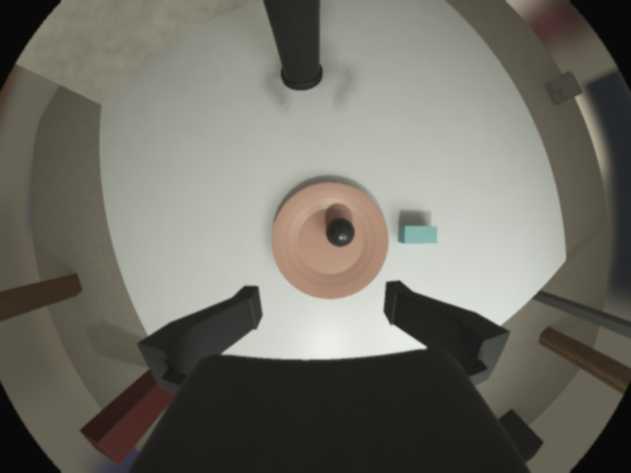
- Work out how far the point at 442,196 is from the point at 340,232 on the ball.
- 236 mm
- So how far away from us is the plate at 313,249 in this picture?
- 391 mm
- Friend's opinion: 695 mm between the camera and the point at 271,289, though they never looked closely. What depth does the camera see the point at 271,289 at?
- 401 mm
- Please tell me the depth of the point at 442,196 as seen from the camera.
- 383 mm
